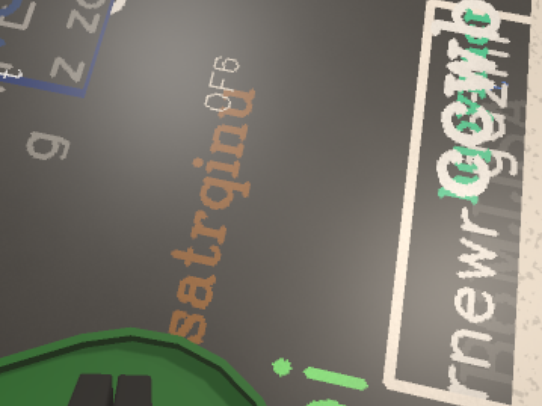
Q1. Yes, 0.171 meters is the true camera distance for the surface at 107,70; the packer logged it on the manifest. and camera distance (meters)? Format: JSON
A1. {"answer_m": 0.171}

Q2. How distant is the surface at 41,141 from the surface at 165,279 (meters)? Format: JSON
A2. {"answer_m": 0.043}

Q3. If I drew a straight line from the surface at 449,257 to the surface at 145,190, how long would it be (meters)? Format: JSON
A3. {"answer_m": 0.067}

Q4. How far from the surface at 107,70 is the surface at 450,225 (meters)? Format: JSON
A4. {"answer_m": 0.086}

